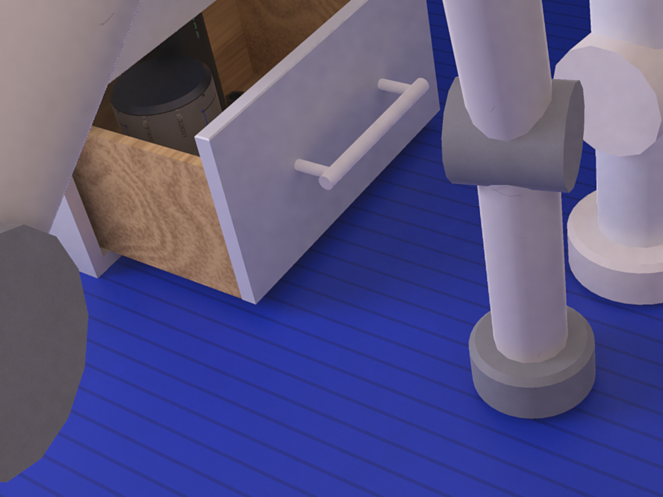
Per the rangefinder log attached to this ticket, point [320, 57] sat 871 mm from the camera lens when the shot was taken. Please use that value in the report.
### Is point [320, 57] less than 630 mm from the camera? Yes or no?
no

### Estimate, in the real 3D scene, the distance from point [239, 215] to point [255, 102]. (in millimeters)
83

